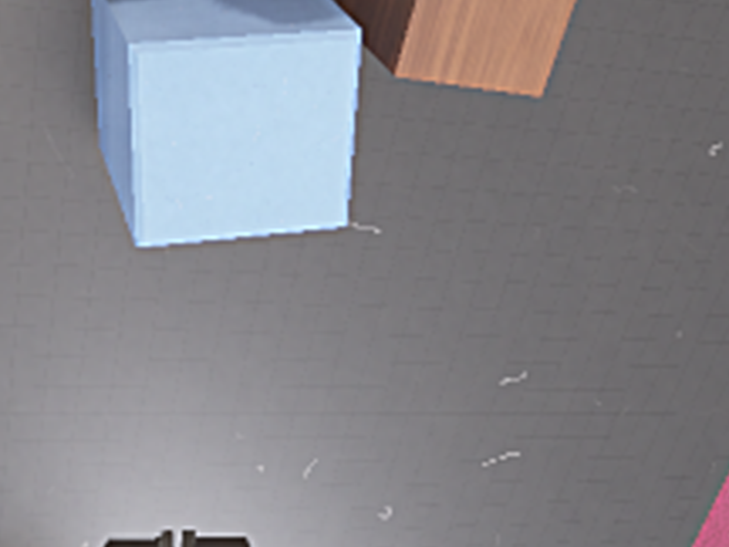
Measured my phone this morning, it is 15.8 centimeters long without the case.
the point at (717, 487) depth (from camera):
41.6 centimeters.
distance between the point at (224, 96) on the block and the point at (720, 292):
20.2 centimeters.
